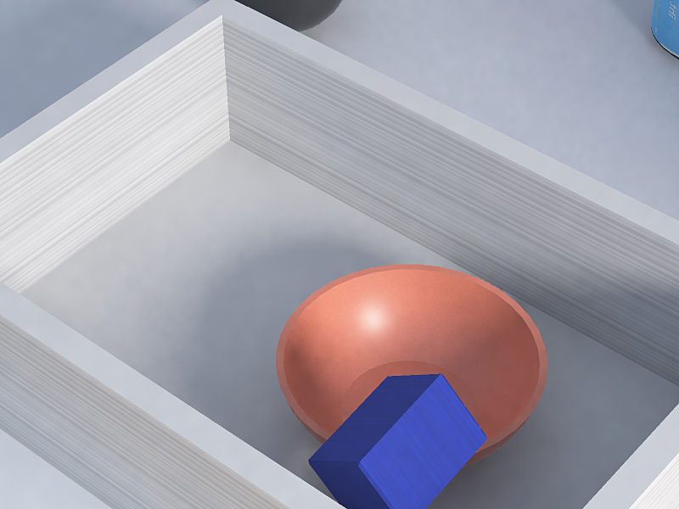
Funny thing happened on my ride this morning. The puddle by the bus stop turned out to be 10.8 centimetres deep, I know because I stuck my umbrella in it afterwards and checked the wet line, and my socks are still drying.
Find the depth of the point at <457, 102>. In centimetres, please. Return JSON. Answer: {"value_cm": 83.4}
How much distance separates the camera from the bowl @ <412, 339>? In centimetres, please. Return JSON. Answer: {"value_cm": 70.2}
